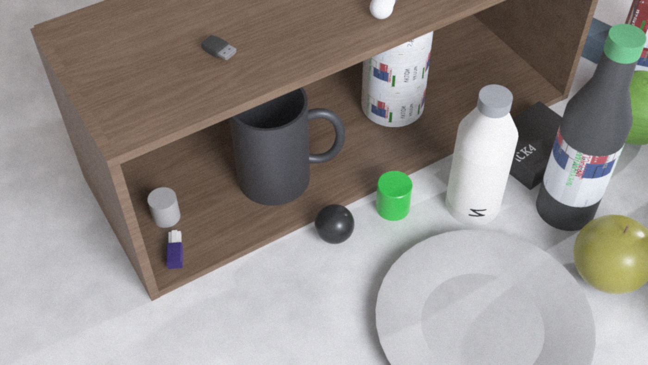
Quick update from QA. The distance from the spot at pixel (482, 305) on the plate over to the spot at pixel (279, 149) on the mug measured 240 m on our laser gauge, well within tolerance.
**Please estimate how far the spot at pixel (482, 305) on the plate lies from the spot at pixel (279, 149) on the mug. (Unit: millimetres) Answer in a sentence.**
That 240 m doesn't fit this picture. I'd estimate 242 mm.

